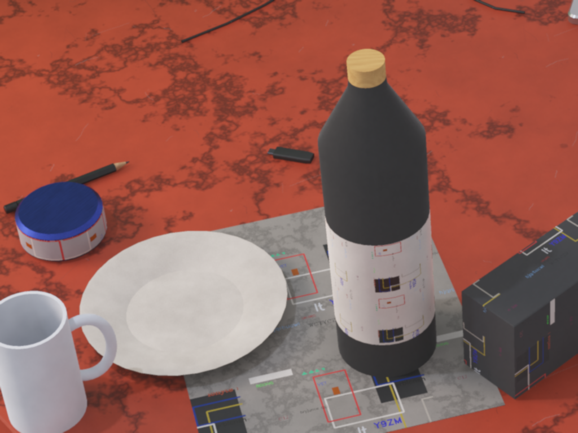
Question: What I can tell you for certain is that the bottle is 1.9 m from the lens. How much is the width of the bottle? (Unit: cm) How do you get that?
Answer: Distance from the camera = 190.0 cm (from the question)
Edges: (325, 215), (429, 210)
Span in pixels = sqrt((429 - 325)**2 + (215 - 210)**2) = 104 px
Focal length ~ 1870 px
Physical span = distance from the camera * span in pixels / focal length = 190.0 * 104 / 1870 = 10.6 cm
